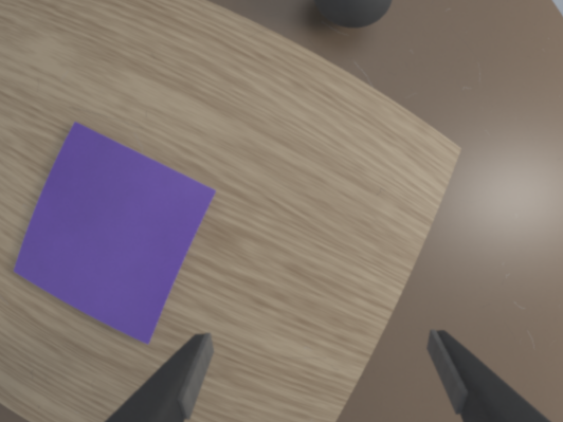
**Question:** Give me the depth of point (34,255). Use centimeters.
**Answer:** 14.9

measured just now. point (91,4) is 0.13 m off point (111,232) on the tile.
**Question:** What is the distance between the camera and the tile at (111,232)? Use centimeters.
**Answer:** 15.8

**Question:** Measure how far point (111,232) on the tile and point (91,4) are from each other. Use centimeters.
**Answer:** 13

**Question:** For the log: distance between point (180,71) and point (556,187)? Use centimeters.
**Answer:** 26.5

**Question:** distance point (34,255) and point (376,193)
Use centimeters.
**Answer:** 18

